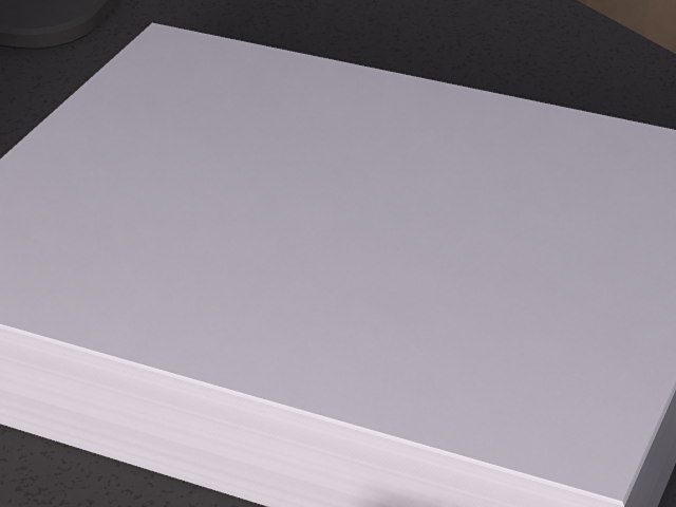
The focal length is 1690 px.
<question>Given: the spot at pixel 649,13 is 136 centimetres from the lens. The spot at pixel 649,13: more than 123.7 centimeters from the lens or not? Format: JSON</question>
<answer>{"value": true}</answer>
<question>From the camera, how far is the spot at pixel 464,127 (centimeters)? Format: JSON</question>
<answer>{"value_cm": 74.5}</answer>
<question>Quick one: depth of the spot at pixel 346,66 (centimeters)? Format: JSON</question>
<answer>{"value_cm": 79.1}</answer>
